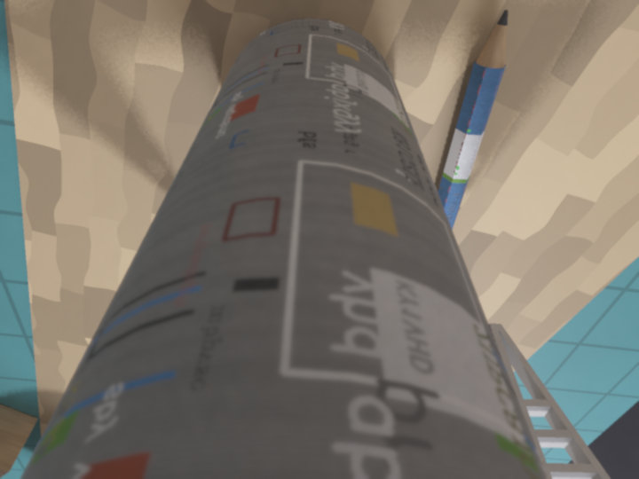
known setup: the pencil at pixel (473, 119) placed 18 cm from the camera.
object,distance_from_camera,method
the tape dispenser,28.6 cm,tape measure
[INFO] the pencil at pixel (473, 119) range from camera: 18 cm
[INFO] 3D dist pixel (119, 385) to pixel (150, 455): 1.1 cm
